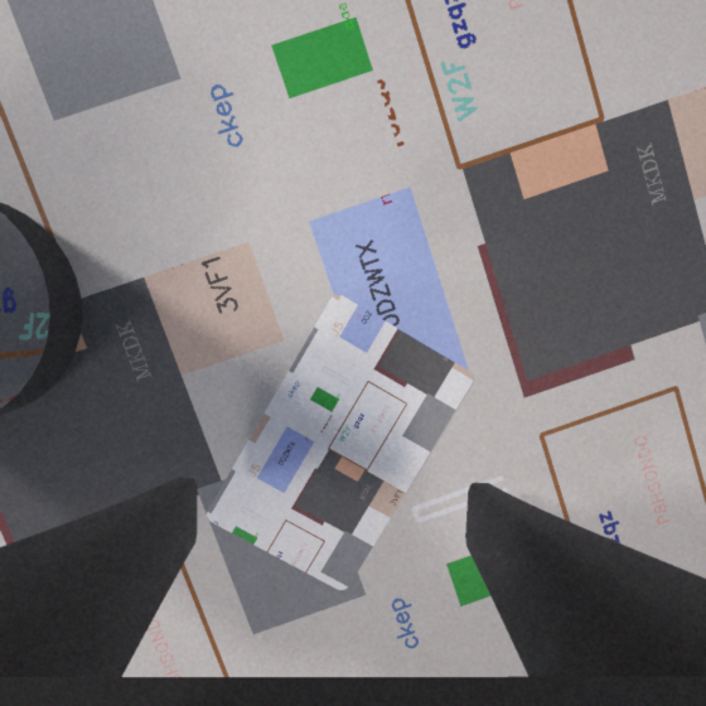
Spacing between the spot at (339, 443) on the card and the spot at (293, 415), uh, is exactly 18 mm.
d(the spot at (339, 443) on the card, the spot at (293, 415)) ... 18 mm
